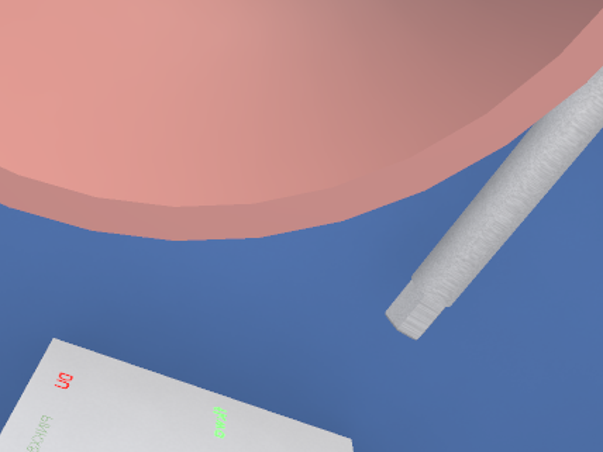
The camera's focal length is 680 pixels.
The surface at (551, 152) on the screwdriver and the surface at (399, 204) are 3.4 cm apart.
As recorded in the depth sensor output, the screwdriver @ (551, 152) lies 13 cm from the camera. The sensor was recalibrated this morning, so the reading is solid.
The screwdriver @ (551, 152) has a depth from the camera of 13 cm.
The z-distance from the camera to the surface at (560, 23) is 5.3 cm.
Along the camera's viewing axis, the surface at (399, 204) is 15.4 cm out.
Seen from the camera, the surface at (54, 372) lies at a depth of 15.4 cm.
